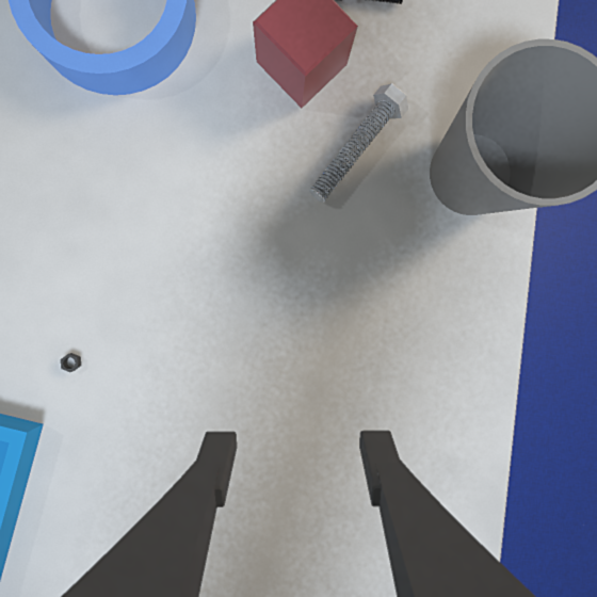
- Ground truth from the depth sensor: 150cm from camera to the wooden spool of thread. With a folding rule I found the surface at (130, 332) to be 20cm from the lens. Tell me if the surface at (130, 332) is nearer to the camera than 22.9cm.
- Yes.
